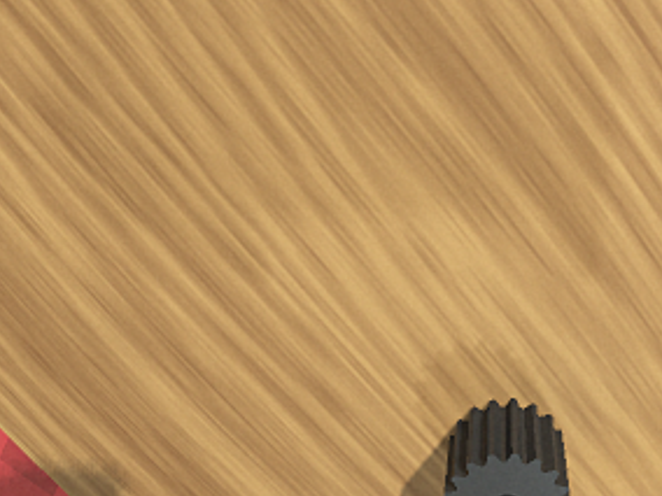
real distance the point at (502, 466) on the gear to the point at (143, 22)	12.5 centimetres.
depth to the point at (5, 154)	18.7 centimetres.
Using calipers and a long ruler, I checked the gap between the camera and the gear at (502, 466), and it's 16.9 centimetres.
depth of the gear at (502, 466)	16.9 centimetres.
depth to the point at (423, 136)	17.2 centimetres.
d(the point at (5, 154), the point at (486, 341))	12.9 centimetres.
